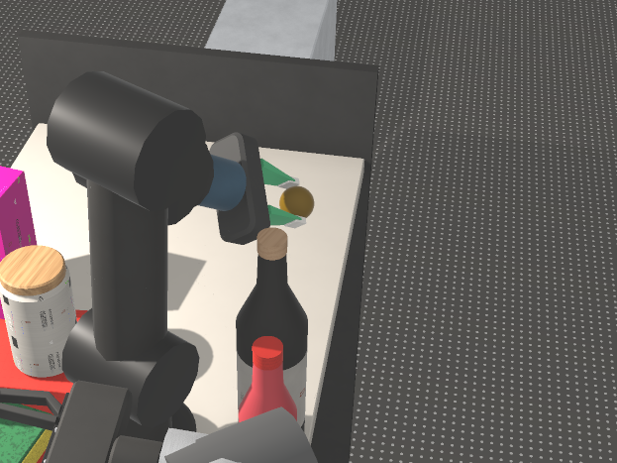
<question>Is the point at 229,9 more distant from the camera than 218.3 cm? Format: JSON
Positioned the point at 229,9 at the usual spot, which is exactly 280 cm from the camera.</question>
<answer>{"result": true}</answer>
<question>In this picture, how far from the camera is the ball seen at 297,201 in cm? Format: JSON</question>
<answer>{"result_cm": 128.2}</answer>
